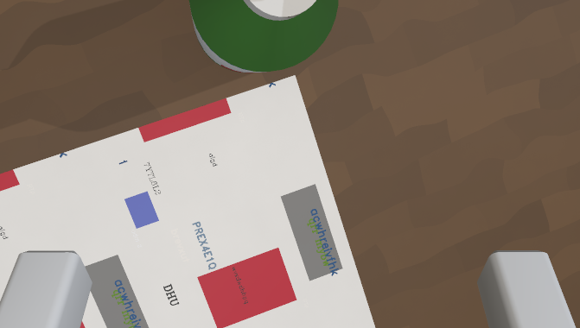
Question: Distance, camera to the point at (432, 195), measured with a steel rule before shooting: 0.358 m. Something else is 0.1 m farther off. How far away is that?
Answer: That comes to 0.458 m.

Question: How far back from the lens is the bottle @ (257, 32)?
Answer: The camera is 0.194 m from the bottle @ (257, 32).

